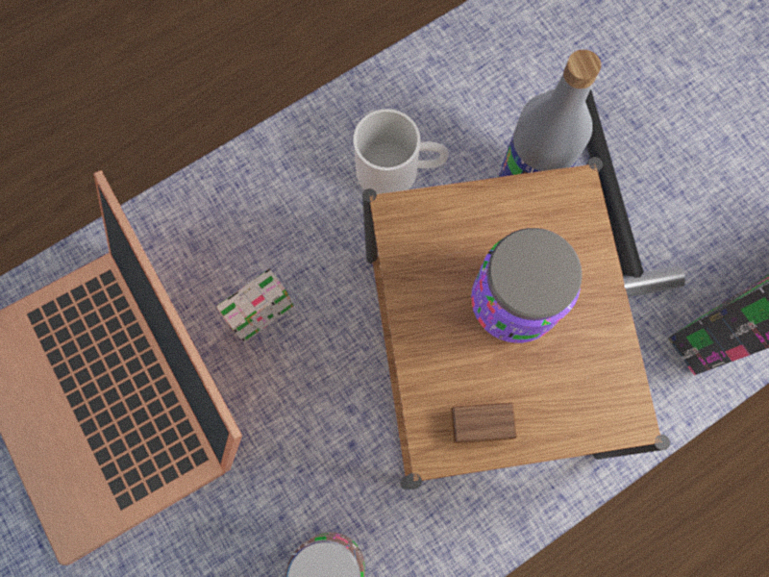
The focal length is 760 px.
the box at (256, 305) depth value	0.856 m
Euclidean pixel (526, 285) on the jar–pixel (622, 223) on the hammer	0.366 m
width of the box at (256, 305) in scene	0.072 m
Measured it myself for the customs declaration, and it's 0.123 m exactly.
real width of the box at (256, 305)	0.123 m
